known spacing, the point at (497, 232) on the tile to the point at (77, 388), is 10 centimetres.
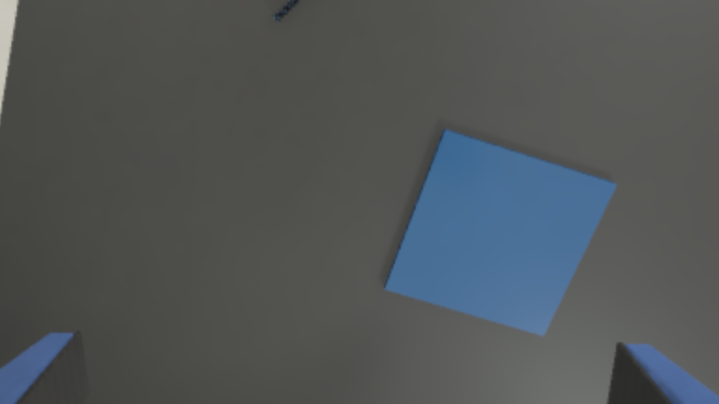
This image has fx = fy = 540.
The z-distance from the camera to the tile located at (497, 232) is 14 centimetres.
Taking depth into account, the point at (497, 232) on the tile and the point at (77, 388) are 10 centimetres apart.
